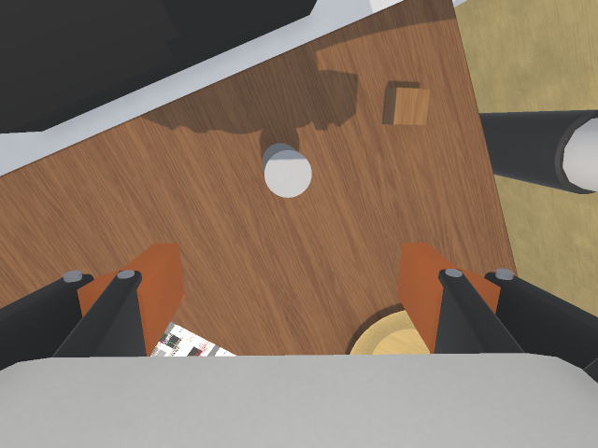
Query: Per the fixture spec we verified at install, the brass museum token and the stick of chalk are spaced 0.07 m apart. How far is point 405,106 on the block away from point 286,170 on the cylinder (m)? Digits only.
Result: 0.139
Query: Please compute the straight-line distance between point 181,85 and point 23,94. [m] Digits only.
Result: 0.388
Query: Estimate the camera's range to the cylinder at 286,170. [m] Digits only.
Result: 0.281
